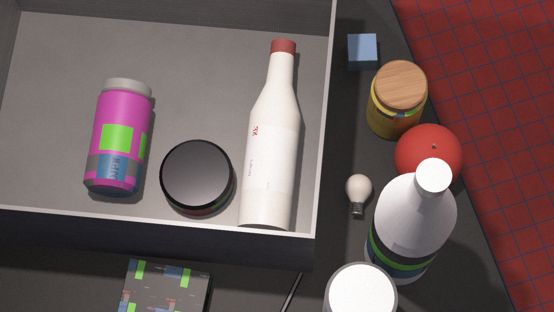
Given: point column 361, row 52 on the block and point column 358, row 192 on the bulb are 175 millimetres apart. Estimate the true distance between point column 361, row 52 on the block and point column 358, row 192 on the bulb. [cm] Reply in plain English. Point column 361, row 52 on the block and point column 358, row 192 on the bulb are 17.5 centimeters apart.
